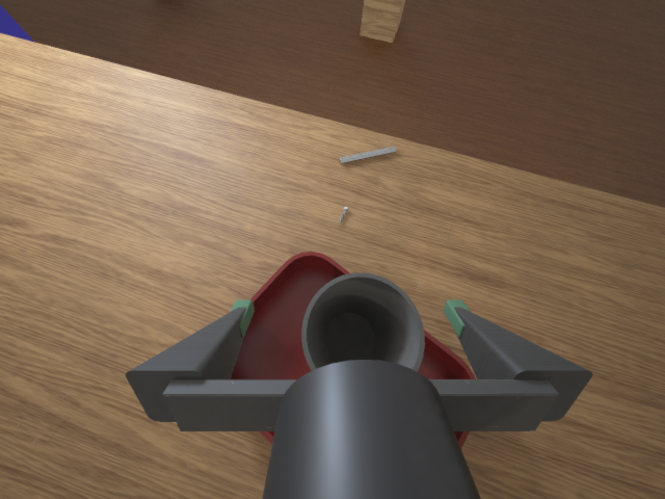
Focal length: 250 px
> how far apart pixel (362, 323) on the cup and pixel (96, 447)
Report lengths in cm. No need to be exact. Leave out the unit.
24
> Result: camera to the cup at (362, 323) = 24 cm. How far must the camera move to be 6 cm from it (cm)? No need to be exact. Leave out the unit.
18
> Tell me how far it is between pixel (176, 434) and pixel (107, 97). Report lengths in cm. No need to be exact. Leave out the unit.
44
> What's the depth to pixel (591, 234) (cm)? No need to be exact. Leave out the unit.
30
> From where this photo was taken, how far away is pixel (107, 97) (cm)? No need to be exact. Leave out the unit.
35
